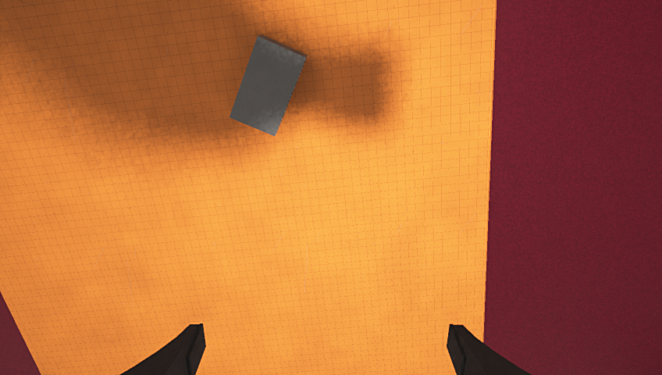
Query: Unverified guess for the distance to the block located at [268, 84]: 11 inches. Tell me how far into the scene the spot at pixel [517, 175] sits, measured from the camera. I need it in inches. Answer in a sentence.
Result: Along the camera's viewing axis, the spot at pixel [517, 175] is 54.9 inches out.
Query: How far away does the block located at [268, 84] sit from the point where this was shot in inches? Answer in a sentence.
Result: The distance between the lens and the block located at [268, 84] is 14.2 inches.
